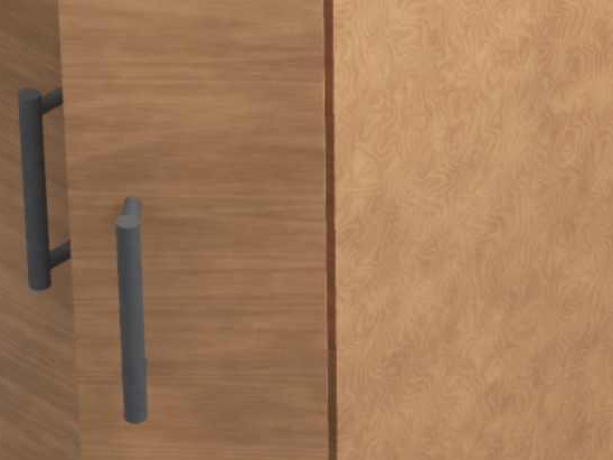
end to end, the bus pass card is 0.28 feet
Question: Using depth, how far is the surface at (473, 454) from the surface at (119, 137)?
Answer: 1 foot

